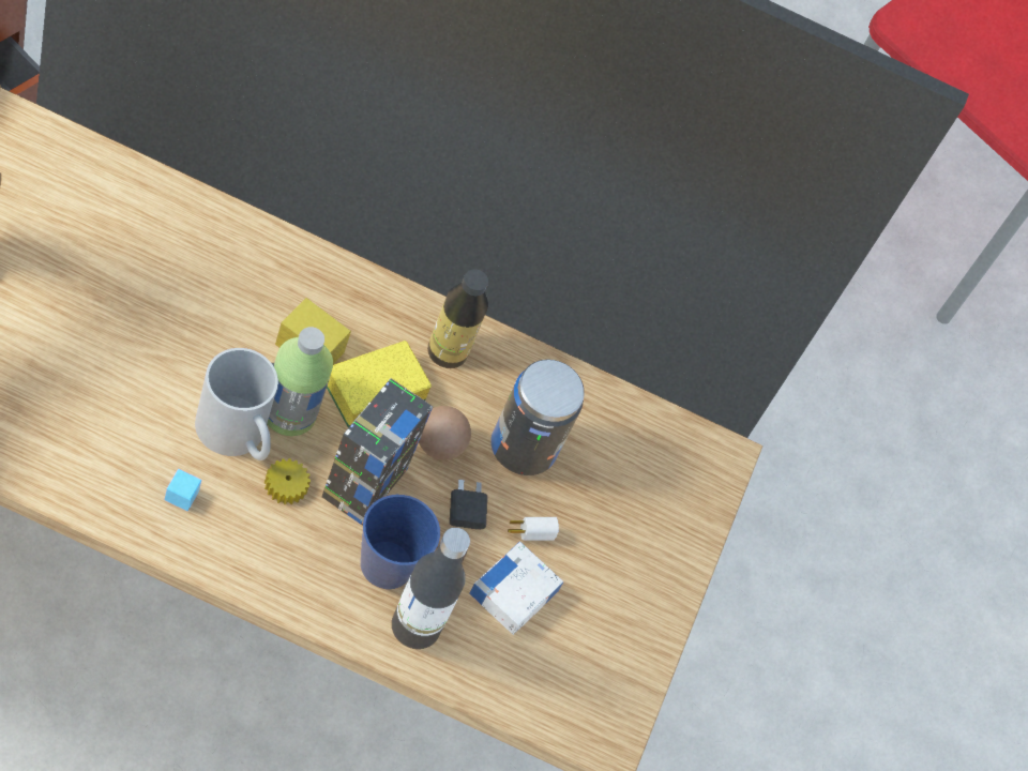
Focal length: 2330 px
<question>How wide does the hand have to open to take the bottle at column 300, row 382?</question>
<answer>0.06 m</answer>
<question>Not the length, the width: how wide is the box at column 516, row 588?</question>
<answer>0.09 m</answer>
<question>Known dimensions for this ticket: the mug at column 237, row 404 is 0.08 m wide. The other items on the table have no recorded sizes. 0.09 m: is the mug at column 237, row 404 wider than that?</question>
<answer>no</answer>
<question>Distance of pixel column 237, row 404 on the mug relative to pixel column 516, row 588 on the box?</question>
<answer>0.39 m</answer>
